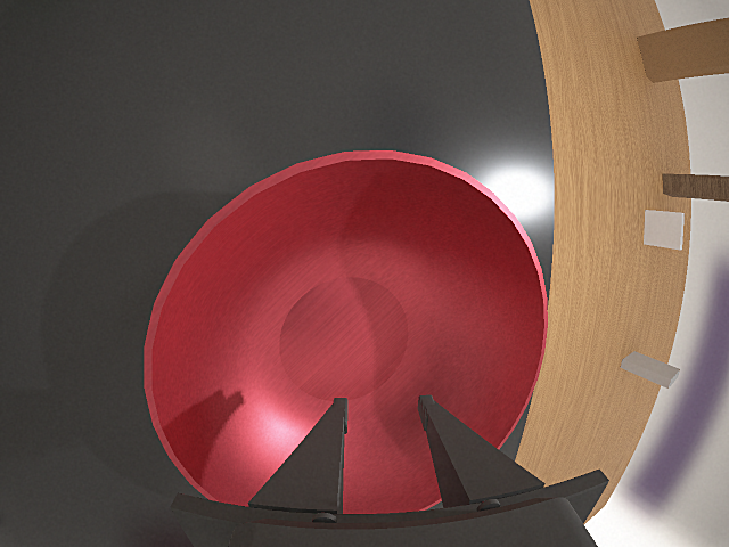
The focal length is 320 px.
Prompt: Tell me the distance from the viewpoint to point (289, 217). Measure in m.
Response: around 0.125 m

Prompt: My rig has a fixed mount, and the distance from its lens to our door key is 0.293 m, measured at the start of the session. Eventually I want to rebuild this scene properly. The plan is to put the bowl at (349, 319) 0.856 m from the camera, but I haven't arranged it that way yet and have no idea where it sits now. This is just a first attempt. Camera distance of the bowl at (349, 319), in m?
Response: around 0.172 m

